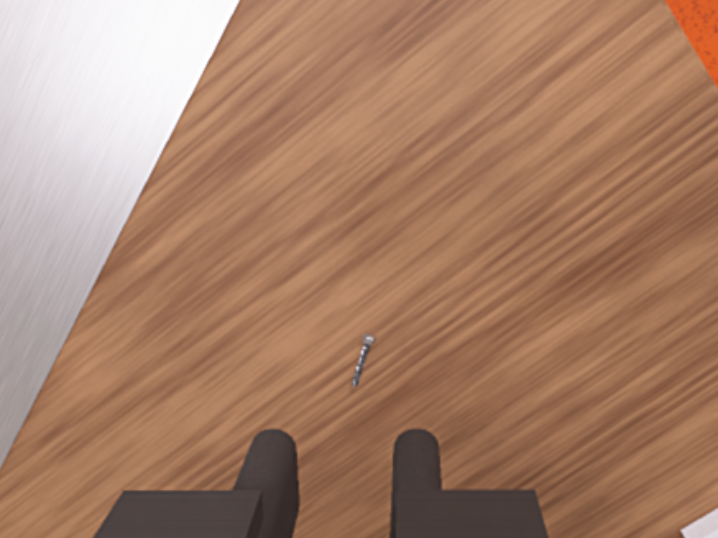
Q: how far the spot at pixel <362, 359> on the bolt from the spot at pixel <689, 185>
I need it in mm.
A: About 143mm
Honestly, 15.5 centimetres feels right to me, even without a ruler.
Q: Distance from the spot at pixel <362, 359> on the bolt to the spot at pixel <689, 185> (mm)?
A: About 143mm
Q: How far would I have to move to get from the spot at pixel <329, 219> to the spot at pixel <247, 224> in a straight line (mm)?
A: About 31mm
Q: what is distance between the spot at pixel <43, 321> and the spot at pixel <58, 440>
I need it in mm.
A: About 54mm
